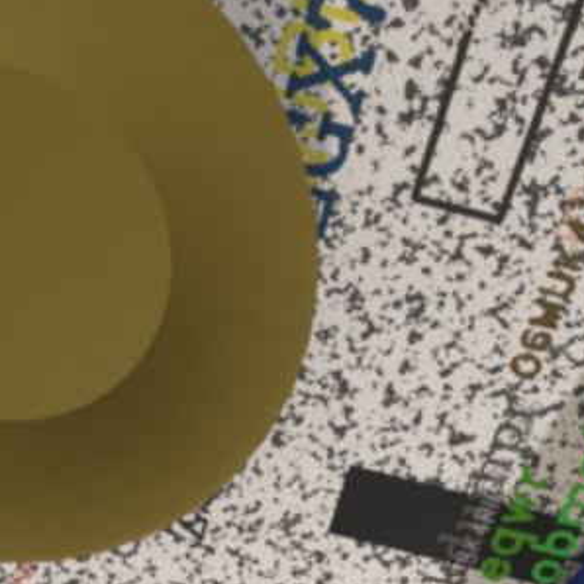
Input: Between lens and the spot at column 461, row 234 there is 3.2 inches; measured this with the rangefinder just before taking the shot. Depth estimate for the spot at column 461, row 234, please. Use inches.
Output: 3.2 inches
